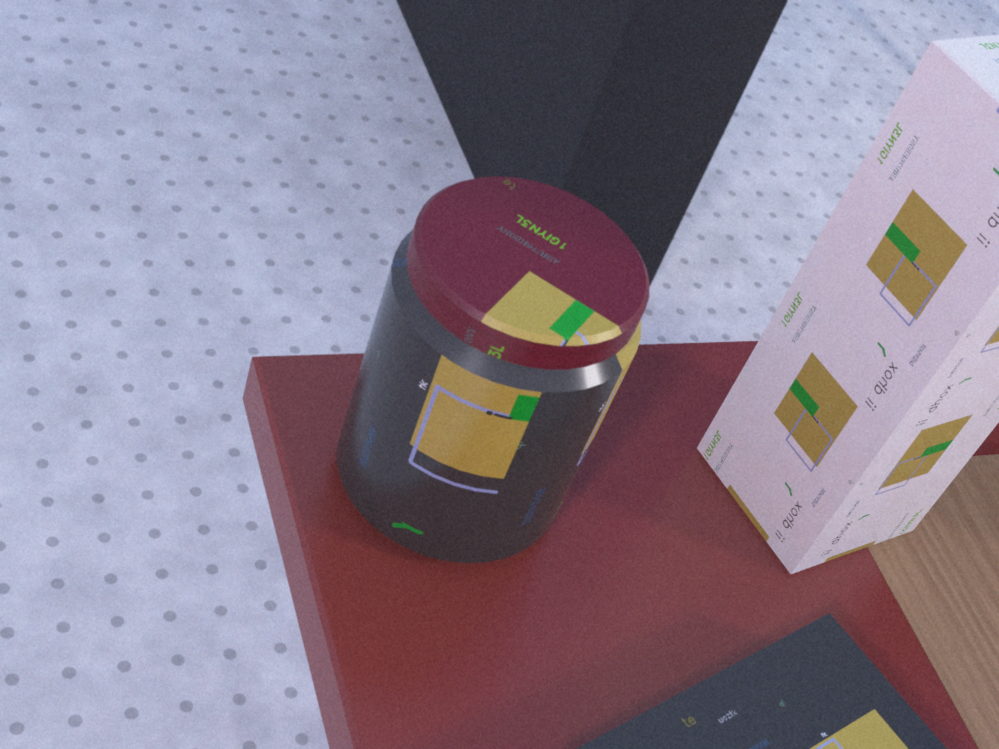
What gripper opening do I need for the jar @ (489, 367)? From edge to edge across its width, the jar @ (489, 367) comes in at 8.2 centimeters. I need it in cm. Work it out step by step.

True size ≈ 8.2 cm (given)
There's nothing to calculate: the width is 8.2 cm.
